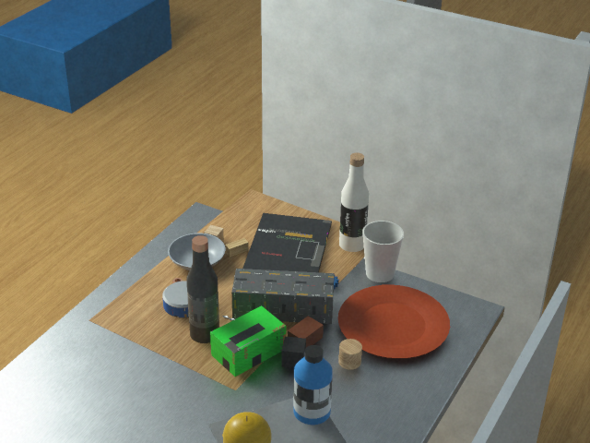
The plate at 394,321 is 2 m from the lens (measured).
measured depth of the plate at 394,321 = 2 m
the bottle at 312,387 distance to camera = 1.61 m
